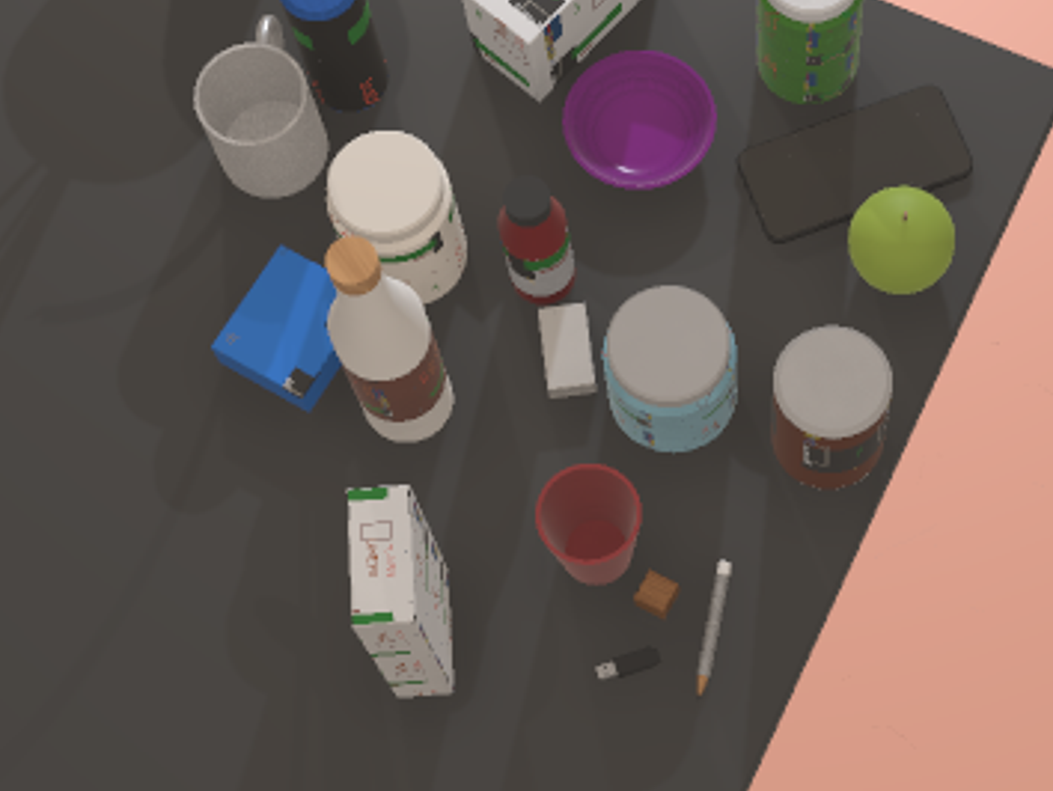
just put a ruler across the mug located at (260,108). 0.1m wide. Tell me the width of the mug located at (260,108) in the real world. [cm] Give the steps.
Actual size ≈ 10.0 cm, as given
So the width is 10.0 cm.
